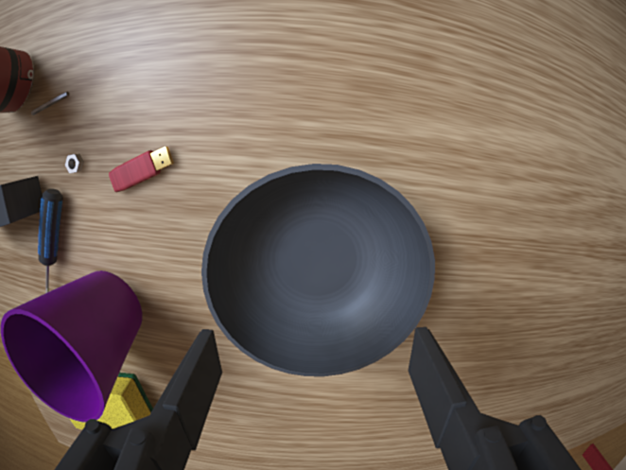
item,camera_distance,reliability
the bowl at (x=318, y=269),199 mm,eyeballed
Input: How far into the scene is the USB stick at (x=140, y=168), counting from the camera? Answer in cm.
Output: 18.2
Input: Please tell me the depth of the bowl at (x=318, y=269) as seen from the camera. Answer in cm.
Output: 21
